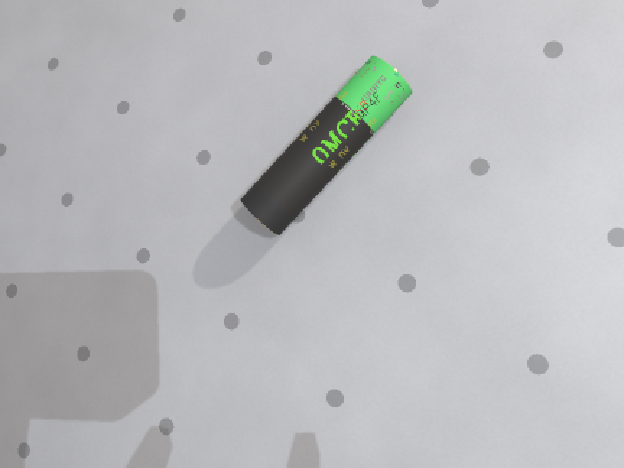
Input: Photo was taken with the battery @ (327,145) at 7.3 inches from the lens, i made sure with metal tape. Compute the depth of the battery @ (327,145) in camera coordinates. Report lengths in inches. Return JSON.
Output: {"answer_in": 7.3}
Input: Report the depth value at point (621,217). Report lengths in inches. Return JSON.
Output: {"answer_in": 7}
